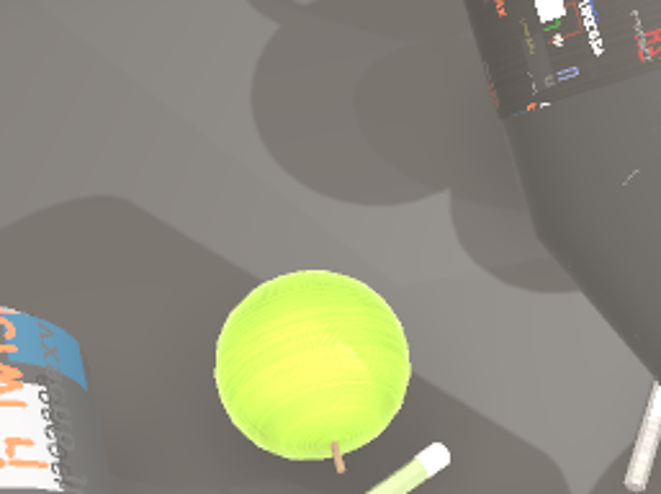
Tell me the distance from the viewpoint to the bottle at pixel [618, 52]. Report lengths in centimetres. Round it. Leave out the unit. 47
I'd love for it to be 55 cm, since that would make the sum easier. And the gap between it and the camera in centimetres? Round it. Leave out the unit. 47
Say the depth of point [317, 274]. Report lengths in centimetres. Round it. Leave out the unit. 54
